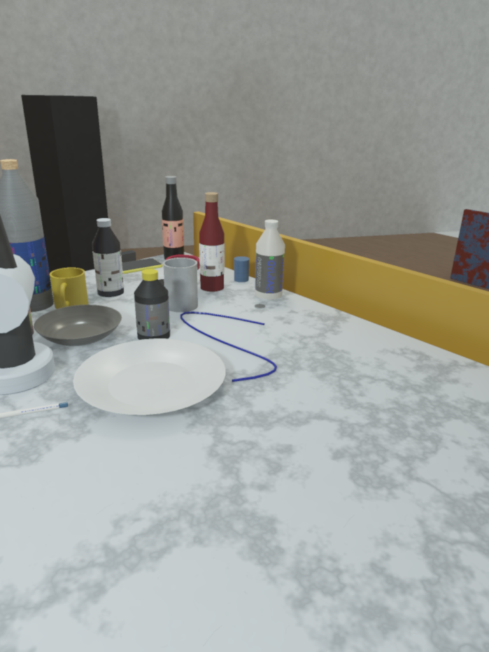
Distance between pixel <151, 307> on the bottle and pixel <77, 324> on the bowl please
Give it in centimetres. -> about 19.2 cm
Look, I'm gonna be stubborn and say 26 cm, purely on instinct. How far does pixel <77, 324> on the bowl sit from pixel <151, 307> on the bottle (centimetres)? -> about 19.2 cm
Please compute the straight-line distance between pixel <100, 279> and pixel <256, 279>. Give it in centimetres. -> about 36.3 cm
